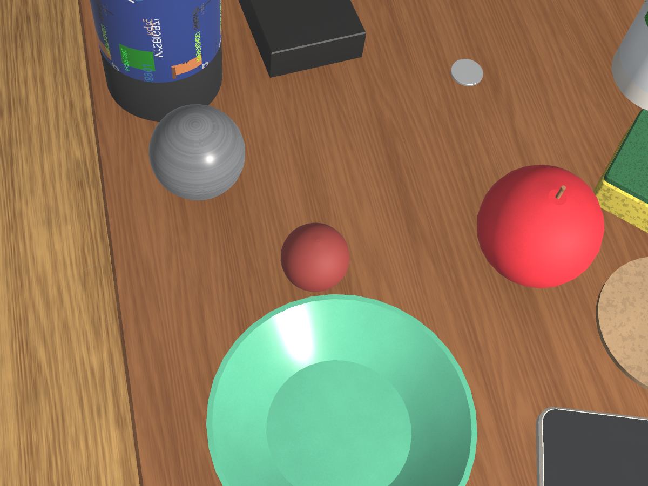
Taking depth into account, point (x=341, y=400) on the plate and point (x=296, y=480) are 5 centimeters apart.
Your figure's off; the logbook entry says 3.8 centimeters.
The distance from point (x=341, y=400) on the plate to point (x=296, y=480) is 3.8 centimeters.
